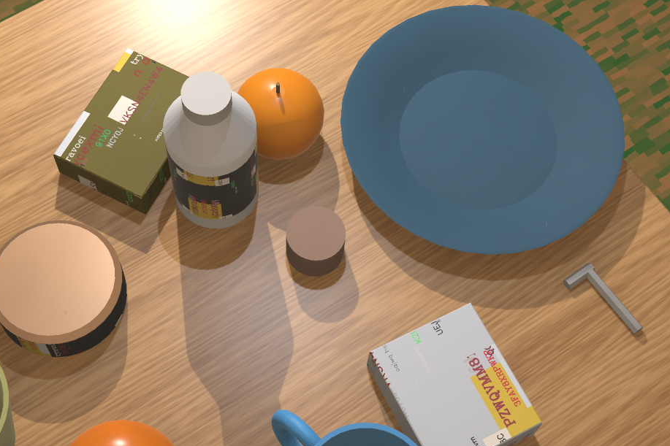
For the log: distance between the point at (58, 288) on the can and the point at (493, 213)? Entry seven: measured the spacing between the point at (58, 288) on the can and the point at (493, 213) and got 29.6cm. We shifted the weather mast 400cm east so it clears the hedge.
According to the information above, 29.6cm.
